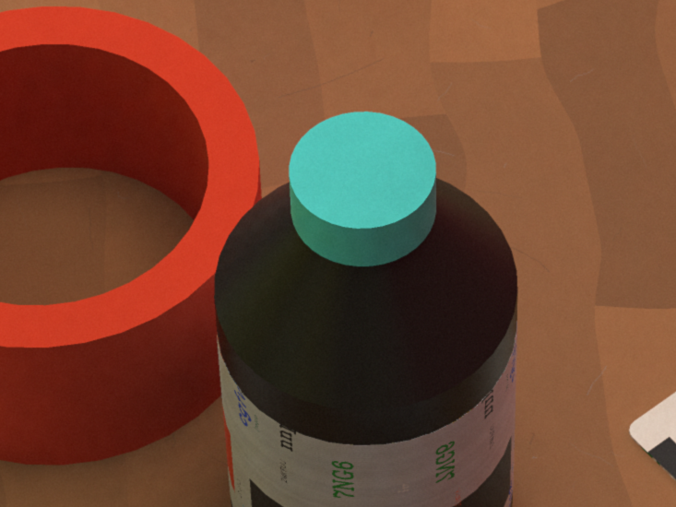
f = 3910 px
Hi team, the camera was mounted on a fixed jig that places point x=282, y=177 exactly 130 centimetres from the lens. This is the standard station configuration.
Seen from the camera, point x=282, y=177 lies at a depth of 130 centimetres.
